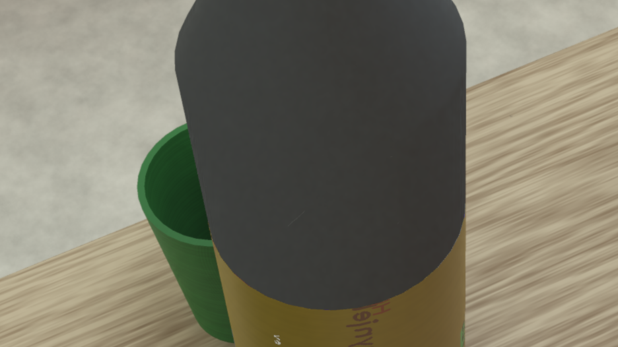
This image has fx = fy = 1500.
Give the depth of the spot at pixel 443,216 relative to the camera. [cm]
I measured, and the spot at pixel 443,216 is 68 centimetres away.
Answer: 68 centimetres
